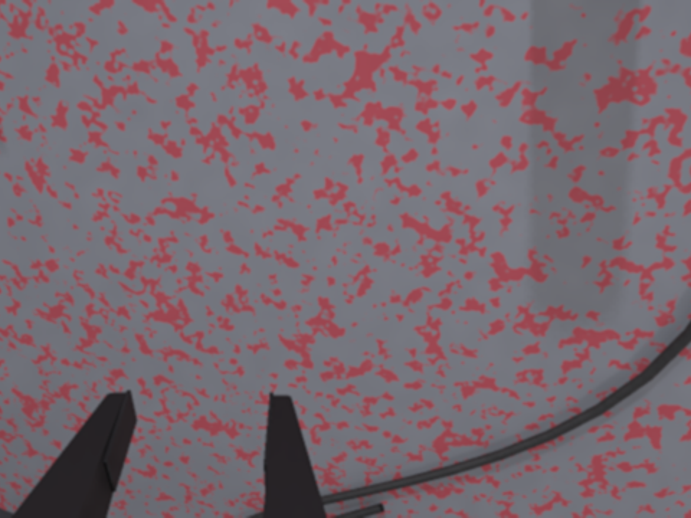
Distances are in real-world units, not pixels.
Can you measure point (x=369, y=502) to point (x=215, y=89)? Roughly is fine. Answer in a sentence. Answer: Going straight from point (x=369, y=502) to point (x=215, y=89) covers 26 cm.
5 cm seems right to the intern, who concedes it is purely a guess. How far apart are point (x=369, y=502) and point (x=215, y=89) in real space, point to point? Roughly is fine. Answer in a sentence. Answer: Going straight from point (x=369, y=502) to point (x=215, y=89) covers 26 cm.
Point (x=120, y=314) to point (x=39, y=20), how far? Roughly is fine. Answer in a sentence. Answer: As the crow flies, point (x=120, y=314) to point (x=39, y=20) is 15 cm.
